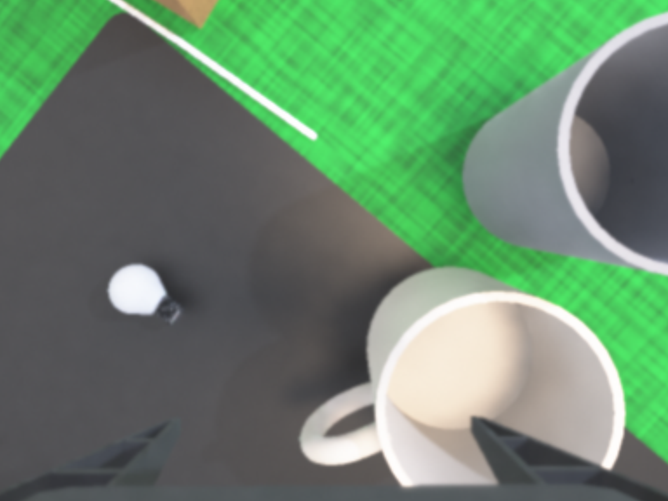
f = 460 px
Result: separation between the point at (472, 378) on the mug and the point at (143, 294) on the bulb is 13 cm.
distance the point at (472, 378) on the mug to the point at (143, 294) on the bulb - 13 cm
